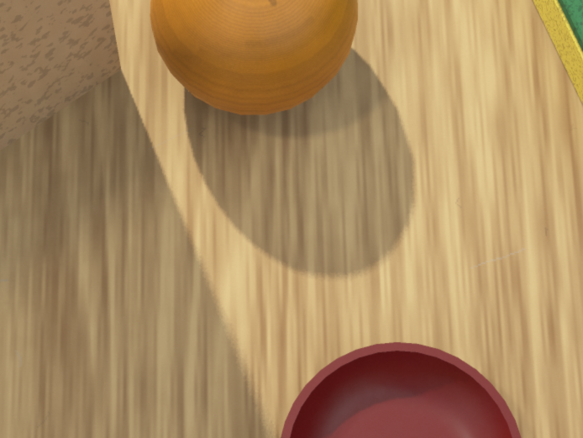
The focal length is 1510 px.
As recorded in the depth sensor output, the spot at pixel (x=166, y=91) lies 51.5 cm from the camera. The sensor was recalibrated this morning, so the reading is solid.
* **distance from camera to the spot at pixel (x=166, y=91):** 51.5 cm
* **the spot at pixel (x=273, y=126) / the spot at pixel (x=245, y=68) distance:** 5 cm
